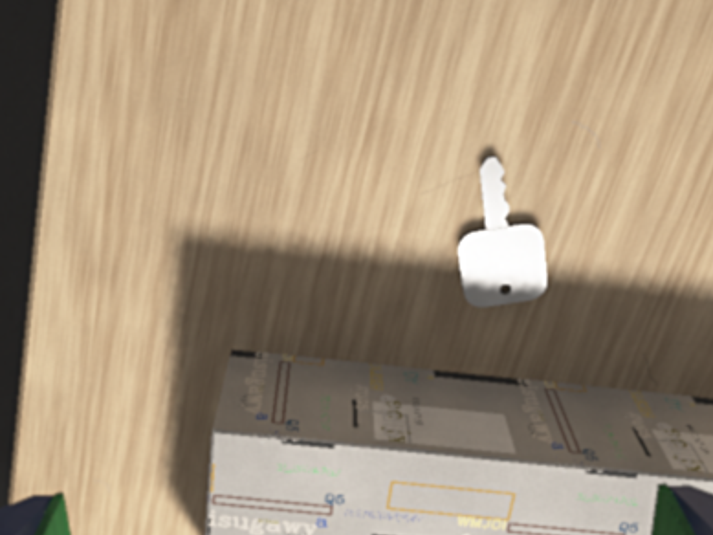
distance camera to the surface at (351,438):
26 centimeters
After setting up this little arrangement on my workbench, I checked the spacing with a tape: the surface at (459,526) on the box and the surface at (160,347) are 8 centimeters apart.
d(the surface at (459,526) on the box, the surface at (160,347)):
8 centimeters
